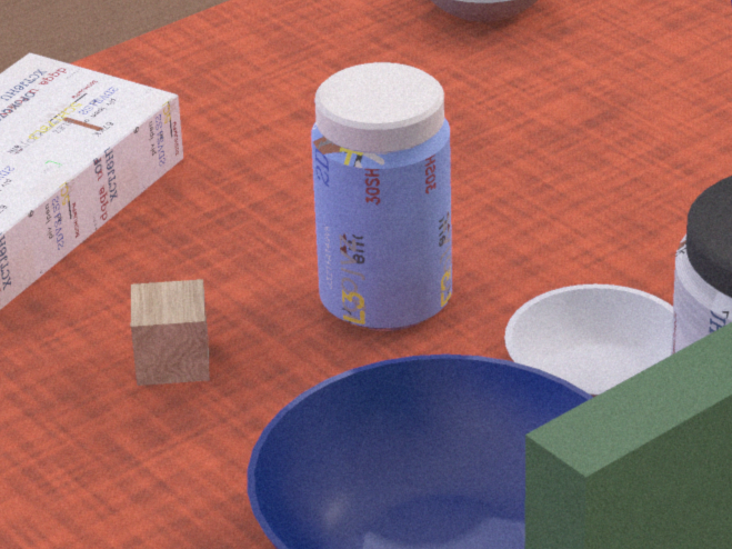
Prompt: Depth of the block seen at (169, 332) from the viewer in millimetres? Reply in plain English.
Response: Seen from the camera, the block seen at (169, 332) lies at a depth of 1045 mm.

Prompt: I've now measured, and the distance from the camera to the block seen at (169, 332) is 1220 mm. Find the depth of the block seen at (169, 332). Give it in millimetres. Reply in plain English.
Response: The block seen at (169, 332) sits 1220 mm from the camera.

